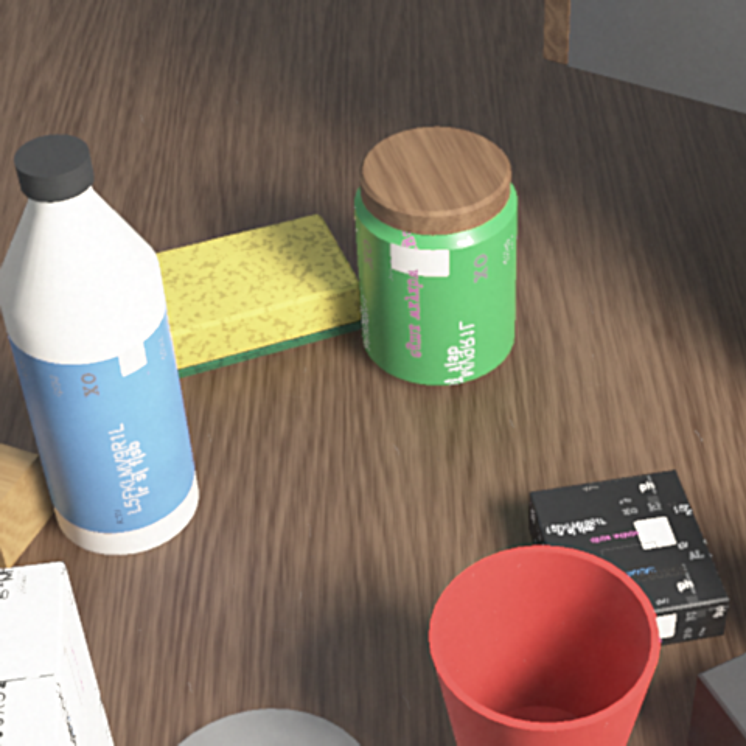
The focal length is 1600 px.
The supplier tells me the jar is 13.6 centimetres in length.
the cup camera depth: 69.3 centimetres.
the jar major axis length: 13.6 centimetres.
